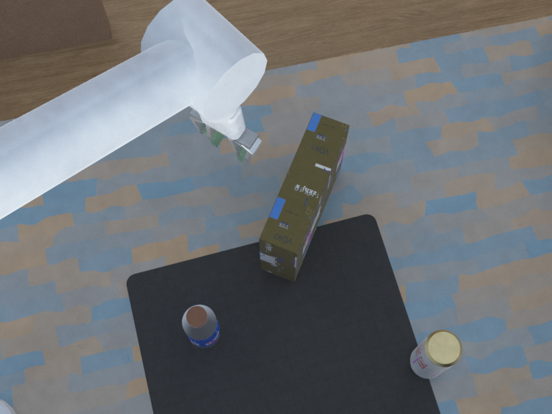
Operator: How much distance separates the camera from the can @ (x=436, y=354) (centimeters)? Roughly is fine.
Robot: Roughly 108 centimetres
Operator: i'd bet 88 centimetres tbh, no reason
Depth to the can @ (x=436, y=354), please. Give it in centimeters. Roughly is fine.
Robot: Roughly 108 centimetres
